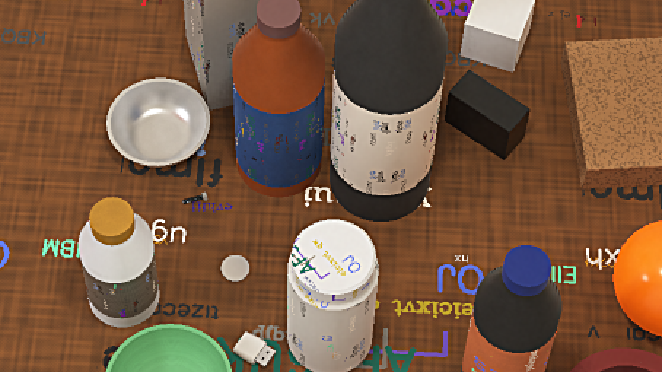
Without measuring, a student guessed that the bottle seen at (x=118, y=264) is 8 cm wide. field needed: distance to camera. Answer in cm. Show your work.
Real span: about 5.1 cm
Endpoints: (81, 267), (155, 256)
Span in the image = sqrt((155 - 81)^2 + (267 - 256)^2) = 75 px
Focal length: about 1830 px
Distance = focal length * real span / span in the image = 1830 * 5.1 / 75 = 124.4 cm
